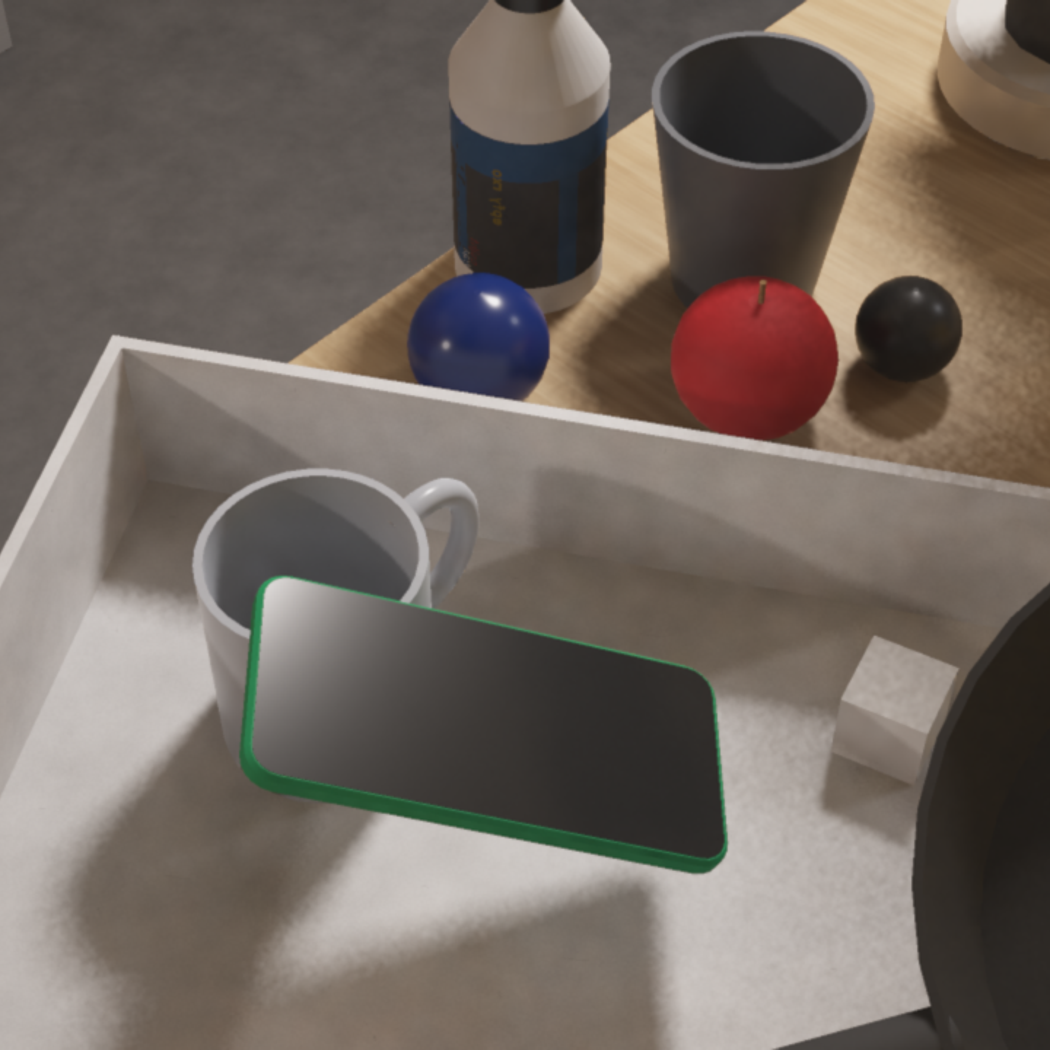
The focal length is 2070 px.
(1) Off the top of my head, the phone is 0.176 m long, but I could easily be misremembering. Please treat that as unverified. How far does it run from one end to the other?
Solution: 0.153 m.
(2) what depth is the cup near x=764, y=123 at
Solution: 0.864 m.
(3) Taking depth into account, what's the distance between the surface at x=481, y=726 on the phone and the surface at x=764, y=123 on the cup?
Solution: 0.349 m.
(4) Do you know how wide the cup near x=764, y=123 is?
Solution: 0.077 m.
